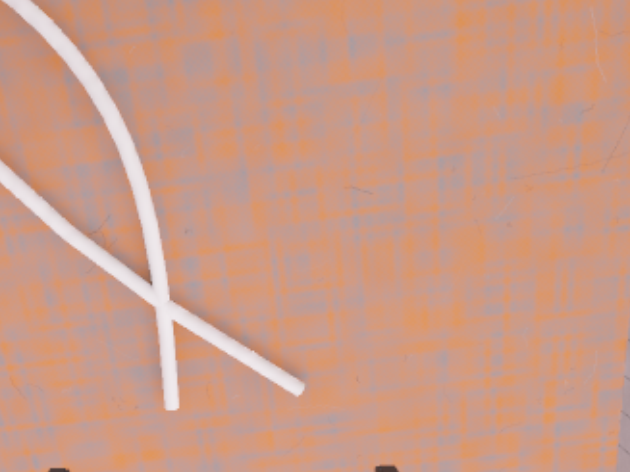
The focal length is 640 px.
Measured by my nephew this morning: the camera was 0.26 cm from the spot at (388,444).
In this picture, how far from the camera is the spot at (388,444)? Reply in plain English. That 0.26 cm doesn't fit this picture. I'd estimate 0.258 m.
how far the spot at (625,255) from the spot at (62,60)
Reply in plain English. The distance is about 0.211 m.
